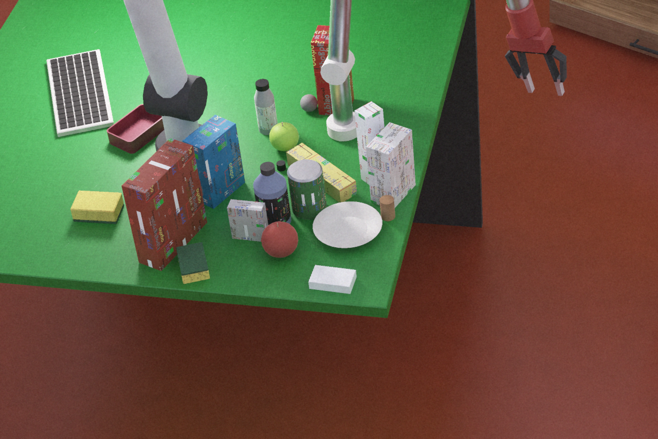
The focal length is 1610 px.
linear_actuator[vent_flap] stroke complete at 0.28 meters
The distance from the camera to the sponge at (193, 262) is 3.26 meters.
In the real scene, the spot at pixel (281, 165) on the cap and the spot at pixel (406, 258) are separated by 0.98 meters, point to point.
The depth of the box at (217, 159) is 3.37 meters.
